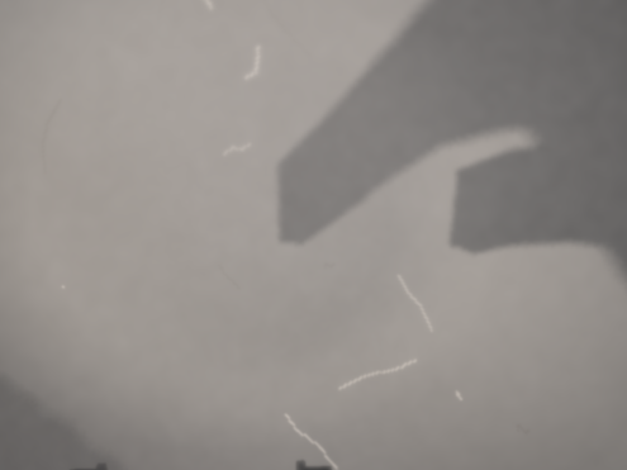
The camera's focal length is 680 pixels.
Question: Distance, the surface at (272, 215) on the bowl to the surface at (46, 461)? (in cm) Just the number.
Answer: 6.3

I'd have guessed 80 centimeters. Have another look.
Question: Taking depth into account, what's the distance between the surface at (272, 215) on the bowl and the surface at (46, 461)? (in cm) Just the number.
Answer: 6.3

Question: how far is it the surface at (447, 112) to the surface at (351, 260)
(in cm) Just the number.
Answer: 3

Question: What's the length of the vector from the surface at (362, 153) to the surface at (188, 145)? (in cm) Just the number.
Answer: 2.6

